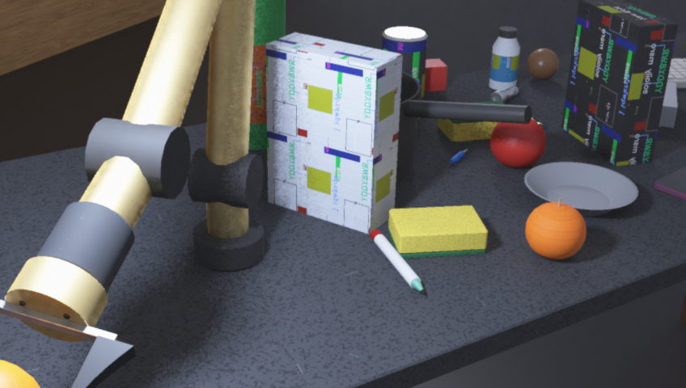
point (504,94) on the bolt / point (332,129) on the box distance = 51.6cm
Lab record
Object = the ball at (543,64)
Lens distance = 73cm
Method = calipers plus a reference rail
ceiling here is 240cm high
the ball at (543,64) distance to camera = 73cm
